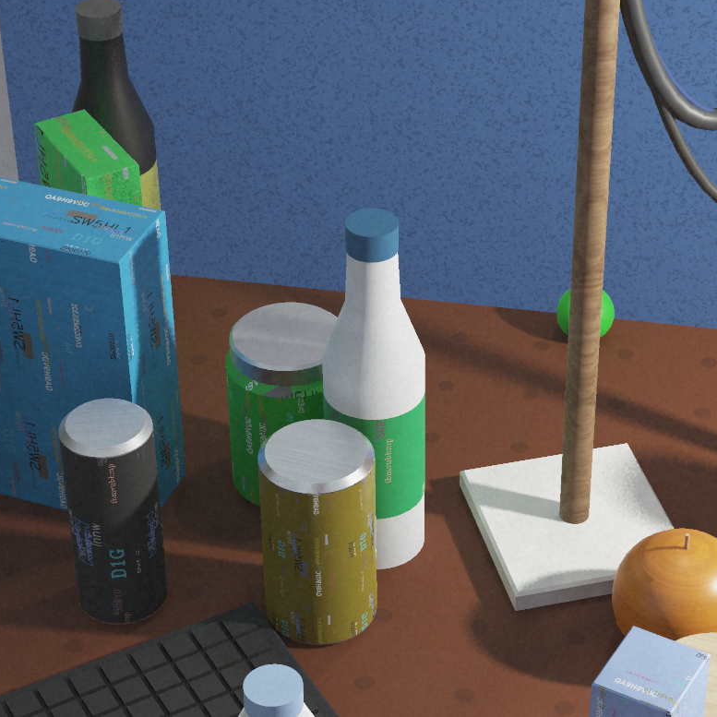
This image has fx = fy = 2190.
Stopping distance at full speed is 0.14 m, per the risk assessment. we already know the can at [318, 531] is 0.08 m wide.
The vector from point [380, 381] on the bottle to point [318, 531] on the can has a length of 0.12 m.
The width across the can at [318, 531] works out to 0.08 m.
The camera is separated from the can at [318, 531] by 1.54 m.
